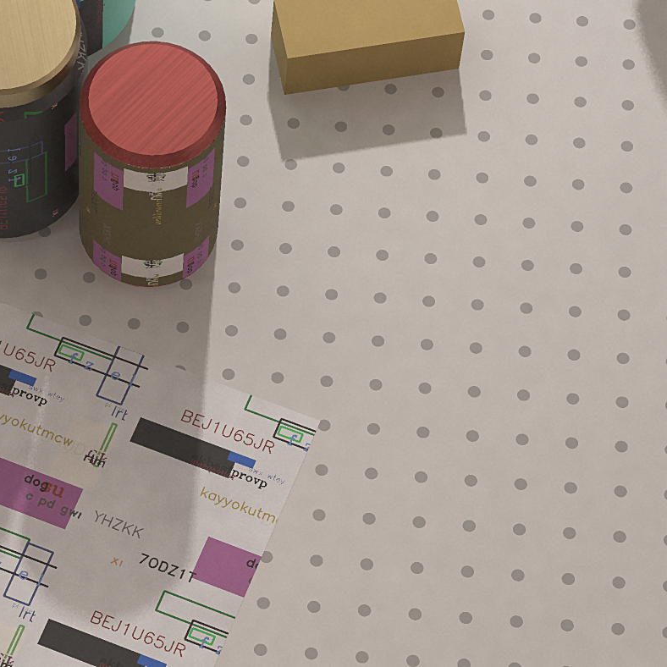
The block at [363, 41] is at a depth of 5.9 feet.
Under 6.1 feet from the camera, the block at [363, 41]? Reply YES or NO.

YES

